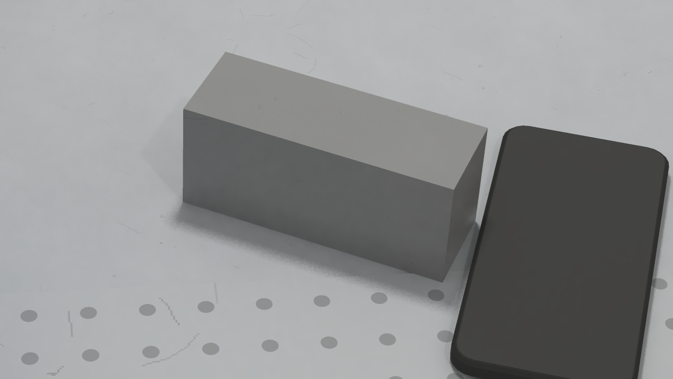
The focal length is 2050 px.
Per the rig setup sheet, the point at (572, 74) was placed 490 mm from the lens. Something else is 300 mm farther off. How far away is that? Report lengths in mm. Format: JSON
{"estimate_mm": 790}
